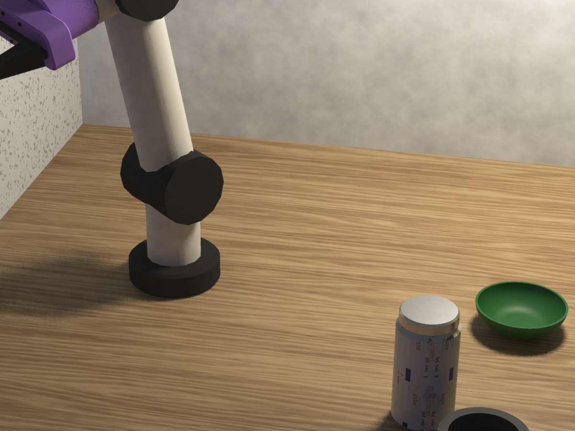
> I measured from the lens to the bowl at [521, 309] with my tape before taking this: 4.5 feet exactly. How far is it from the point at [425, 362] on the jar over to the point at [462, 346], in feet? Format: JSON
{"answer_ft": 0.6}
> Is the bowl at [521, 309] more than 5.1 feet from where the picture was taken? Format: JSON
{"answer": false}
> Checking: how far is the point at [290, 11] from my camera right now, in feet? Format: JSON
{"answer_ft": 5.5}
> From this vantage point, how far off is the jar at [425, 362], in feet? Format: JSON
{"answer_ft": 3.8}
